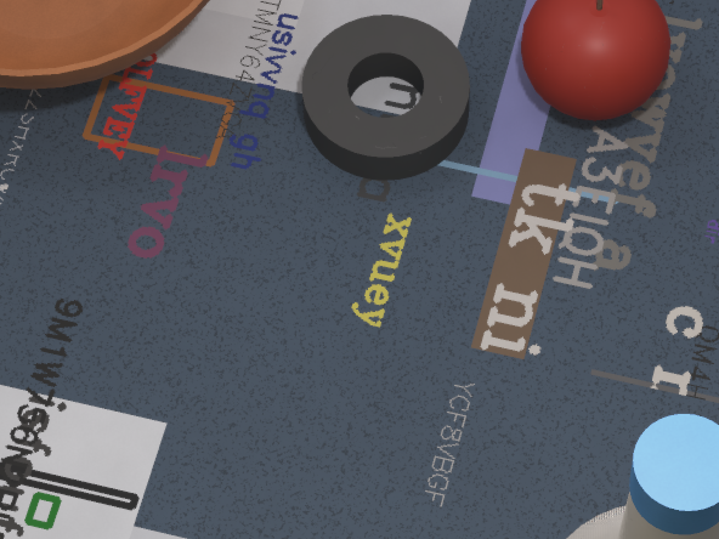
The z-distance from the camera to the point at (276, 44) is 48.5 inches.
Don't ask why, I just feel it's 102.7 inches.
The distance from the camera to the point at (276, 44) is 48.5 inches.
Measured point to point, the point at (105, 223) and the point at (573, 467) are 8.7 inches apart.
